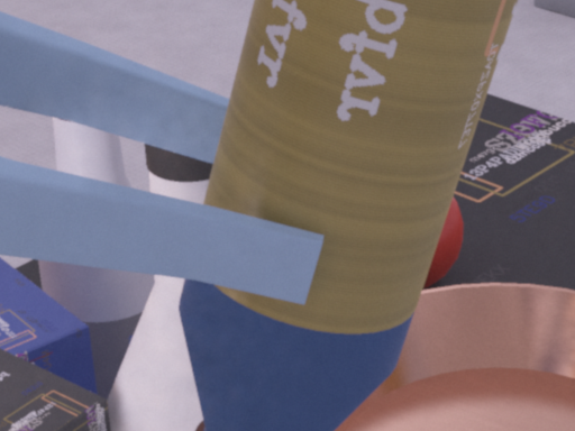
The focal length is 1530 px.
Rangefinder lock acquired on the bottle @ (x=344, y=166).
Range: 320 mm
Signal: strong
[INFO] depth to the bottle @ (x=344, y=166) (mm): 320
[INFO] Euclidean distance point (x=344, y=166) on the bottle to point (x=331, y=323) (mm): 38
